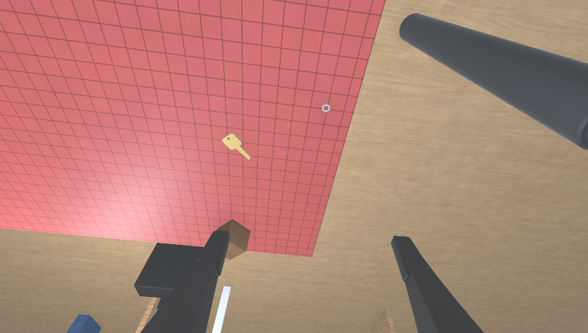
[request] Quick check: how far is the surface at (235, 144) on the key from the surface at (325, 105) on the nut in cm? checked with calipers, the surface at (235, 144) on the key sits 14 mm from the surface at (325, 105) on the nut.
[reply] It looks closer to 14 centimetres, so I'd double-check that 14 mm.
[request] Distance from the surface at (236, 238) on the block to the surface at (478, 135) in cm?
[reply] 120.1 centimetres
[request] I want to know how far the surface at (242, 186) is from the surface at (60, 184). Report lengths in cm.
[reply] 31 centimetres
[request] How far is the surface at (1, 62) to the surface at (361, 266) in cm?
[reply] 193.4 centimetres
